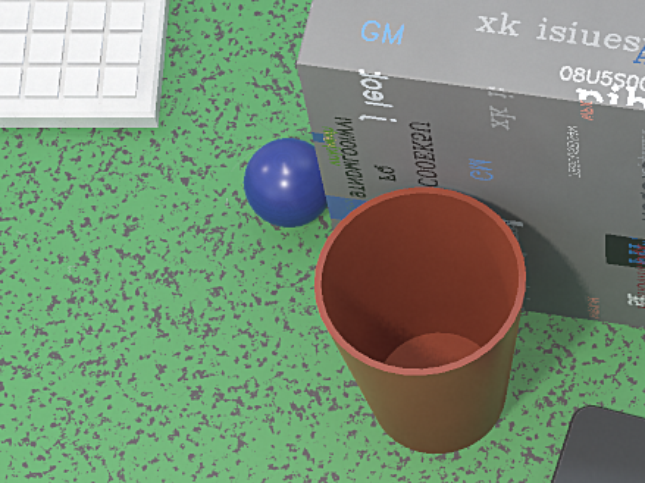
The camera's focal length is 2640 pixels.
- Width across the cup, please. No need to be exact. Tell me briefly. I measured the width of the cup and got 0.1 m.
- The stated value is 0.1 m.
